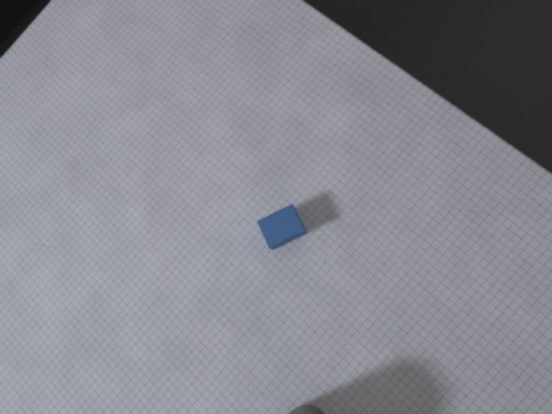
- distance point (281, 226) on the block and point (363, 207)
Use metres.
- The vector from point (281, 226) on the block to point (363, 207) has a length of 0.1 m.
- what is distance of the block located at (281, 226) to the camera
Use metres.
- The z-distance from the camera to the block located at (281, 226) is 0.49 m.
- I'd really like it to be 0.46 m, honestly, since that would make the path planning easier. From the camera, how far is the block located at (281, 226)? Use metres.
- Seen from the camera, the block located at (281, 226) lies at a depth of 0.49 m.
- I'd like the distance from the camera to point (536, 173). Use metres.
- The scene depth at point (536, 173) is 0.48 m.
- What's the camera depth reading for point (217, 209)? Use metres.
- Point (217, 209) has a depth from the camera of 0.53 m.
